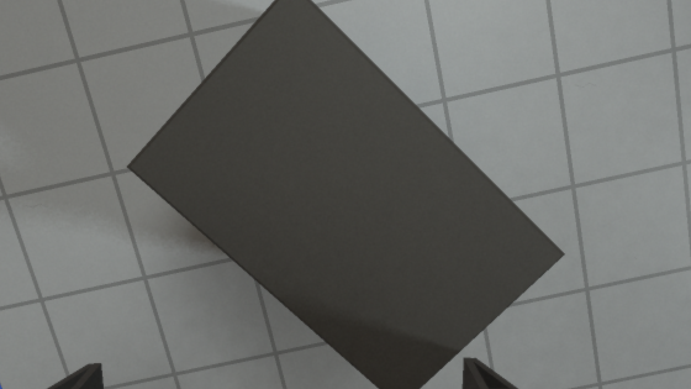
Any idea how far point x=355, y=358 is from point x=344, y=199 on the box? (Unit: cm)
3.8
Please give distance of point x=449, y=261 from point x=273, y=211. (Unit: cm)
4
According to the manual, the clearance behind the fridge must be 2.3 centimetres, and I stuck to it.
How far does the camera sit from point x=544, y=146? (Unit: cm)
21.9
